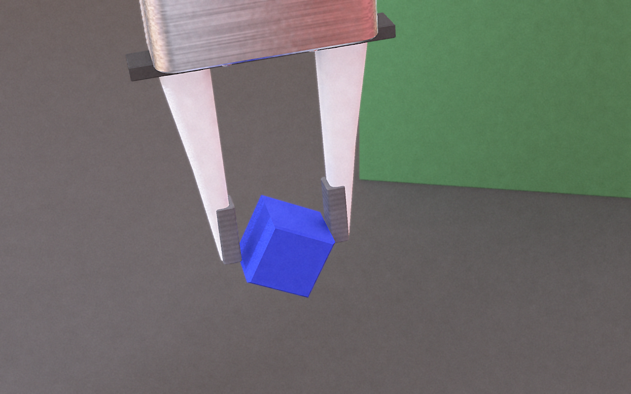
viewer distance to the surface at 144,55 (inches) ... 16
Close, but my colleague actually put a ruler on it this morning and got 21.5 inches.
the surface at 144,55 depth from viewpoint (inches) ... 21.5
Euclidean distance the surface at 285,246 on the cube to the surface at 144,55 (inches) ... 5.3
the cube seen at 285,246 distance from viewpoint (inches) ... 23.4
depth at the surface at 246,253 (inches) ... 24.2
